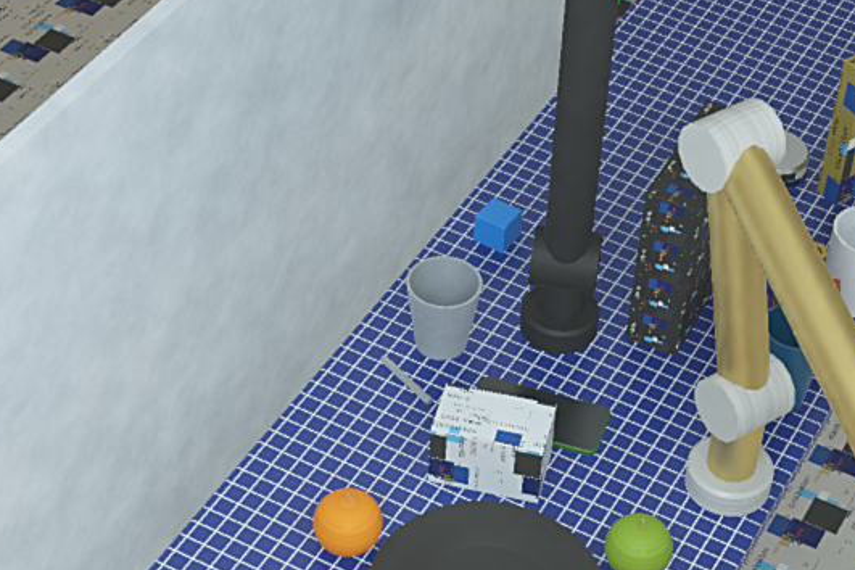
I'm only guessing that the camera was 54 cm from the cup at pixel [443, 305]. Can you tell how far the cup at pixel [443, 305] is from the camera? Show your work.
Physical size ~ 7.3 cm
Opposite edges: (409, 299), (474, 316)
Size in the image = sqrt((474 - 409)**2 + (316 - 299)**2) = 67 px
Focal length ~ 2170 px
Depth = focal length * physical size / size in the image = 2170 * 7.3 / 67 = 236.4 cm
